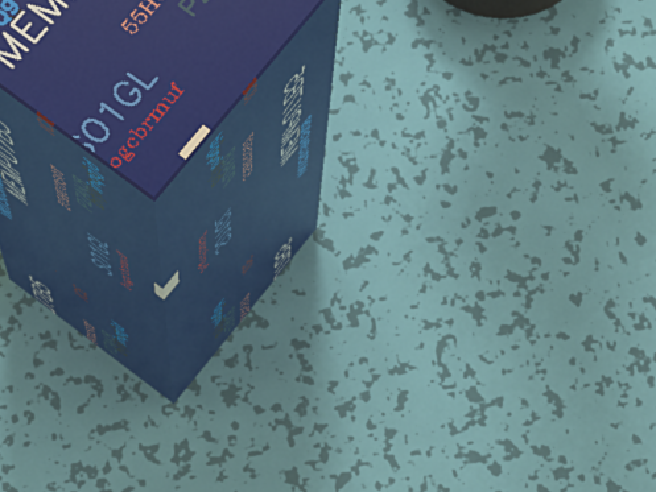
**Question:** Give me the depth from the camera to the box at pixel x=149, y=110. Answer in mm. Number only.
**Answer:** 568

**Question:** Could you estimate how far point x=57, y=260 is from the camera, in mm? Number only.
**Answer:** 687

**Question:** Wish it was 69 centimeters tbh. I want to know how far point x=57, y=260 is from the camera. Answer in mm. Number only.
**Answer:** 687

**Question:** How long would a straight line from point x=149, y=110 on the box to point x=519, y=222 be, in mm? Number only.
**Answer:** 235

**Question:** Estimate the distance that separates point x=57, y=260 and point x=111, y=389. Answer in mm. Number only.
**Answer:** 76

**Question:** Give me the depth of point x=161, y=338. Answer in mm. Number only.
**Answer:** 679

